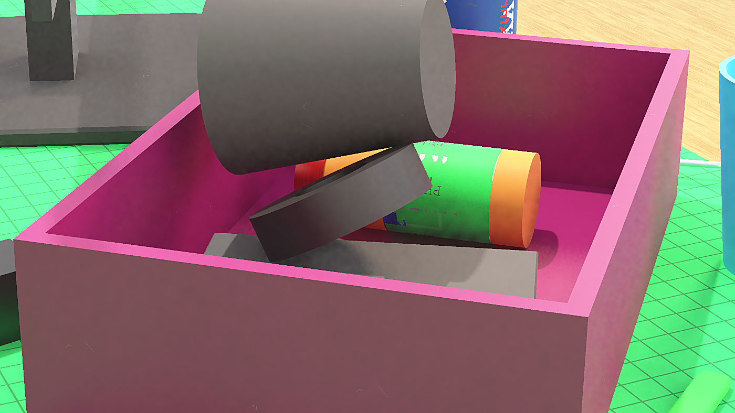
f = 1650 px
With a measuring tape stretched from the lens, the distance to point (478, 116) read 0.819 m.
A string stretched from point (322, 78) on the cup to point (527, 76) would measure 0.184 m.
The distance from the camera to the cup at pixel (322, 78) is 0.648 m.
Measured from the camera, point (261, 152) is 0.67 m away.
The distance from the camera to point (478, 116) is 0.819 m.
